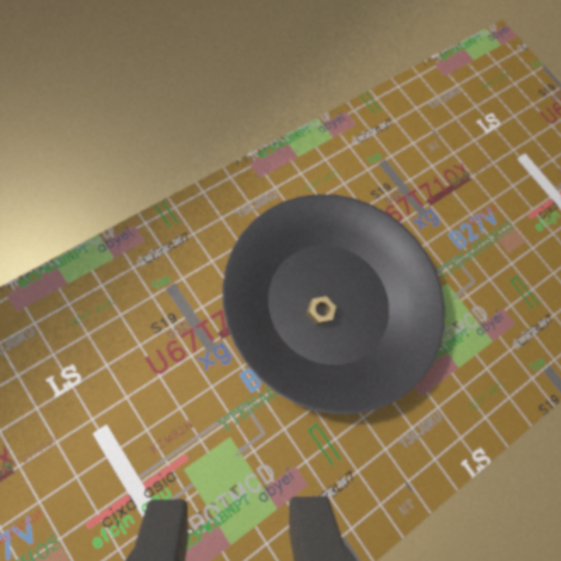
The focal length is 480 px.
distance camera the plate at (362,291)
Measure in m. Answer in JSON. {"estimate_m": 0.41}
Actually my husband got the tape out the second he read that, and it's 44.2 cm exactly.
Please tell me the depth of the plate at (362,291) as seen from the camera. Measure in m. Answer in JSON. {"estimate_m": 0.442}
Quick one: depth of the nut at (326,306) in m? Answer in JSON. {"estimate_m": 0.424}
